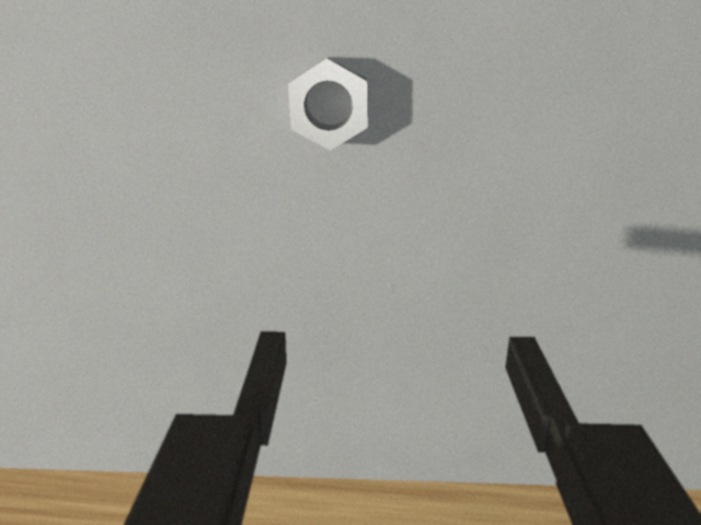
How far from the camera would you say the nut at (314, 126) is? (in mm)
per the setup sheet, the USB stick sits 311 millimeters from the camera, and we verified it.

247 millimeters

